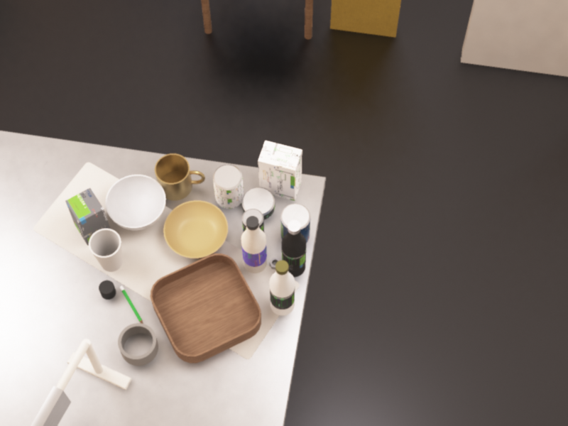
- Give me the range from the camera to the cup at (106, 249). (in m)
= 2.72
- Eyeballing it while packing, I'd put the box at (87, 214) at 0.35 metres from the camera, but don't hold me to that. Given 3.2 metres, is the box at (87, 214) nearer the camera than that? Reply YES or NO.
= YES
